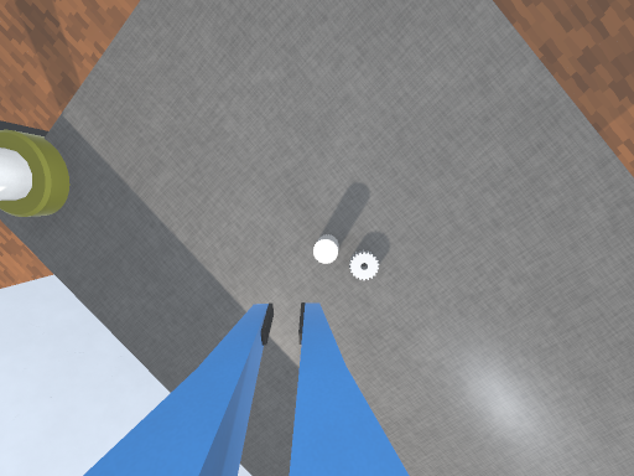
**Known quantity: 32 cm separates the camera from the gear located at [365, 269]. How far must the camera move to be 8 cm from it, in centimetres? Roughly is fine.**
24

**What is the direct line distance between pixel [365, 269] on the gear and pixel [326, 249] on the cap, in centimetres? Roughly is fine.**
6

